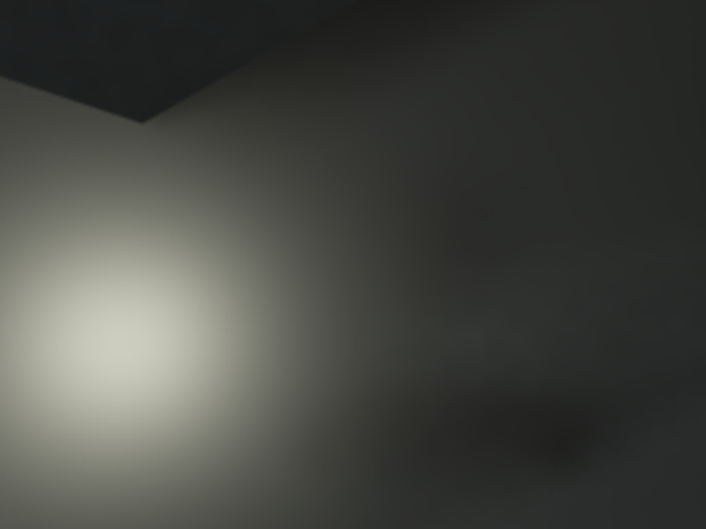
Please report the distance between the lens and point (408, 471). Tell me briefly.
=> Depth: 213 millimeters.
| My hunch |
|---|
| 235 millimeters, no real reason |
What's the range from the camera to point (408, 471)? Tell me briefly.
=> Roughly 213 millimeters.
